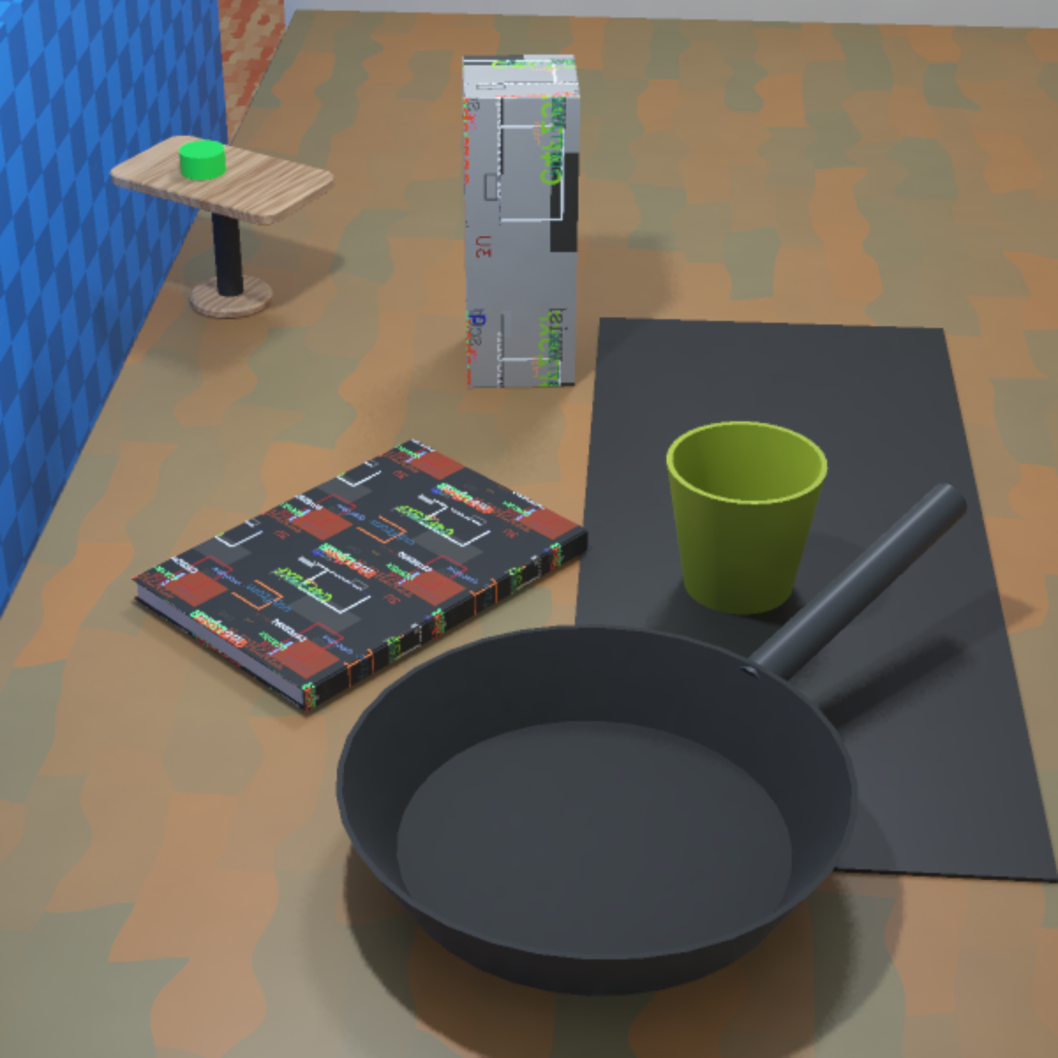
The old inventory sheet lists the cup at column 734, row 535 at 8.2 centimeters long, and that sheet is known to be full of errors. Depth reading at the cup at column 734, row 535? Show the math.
Actual size ≈ 10.7 cm
Edge pixels: (746, 422), (746, 612)
Size in pixels = 612 - 422 = 190 px
Focal length ≈ 2140 px
Depth = focal length * actual size / size in pixels = 2140 * 10.7 / 190 = 120.5 cm
